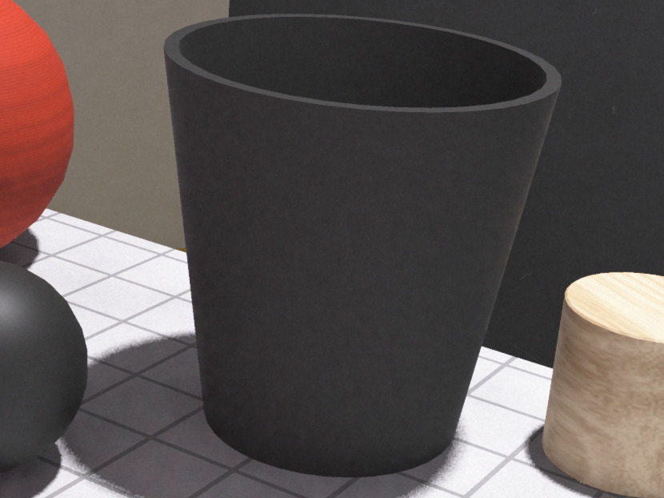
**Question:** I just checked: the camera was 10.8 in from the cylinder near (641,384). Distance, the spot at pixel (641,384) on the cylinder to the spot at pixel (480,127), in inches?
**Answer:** Around 2.5 in

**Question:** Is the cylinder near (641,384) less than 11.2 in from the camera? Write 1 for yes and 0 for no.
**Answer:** 1

